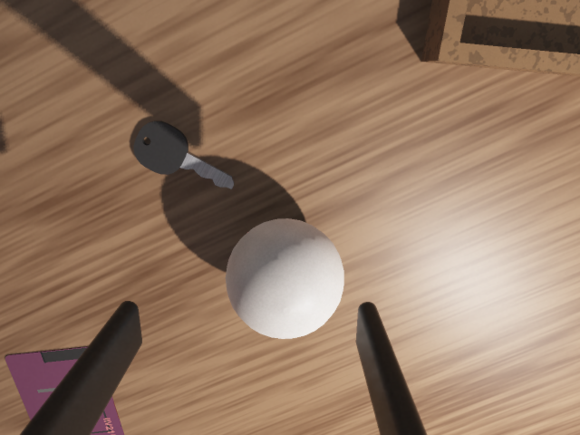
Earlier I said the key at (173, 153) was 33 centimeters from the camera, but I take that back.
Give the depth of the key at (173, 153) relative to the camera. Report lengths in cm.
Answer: 19.6 centimeters
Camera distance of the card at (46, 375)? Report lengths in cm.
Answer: 24.1 centimeters
